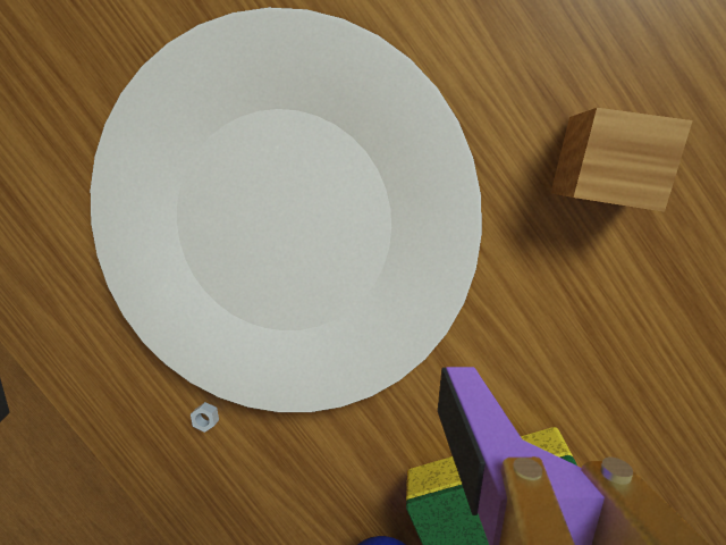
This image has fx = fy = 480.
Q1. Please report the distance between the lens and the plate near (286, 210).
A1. 11.6 inches

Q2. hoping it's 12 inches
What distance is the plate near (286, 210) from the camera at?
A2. 11.6 inches

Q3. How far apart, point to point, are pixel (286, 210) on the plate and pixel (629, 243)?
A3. 7.9 inches

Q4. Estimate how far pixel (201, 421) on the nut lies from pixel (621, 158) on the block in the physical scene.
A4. 11.9 inches

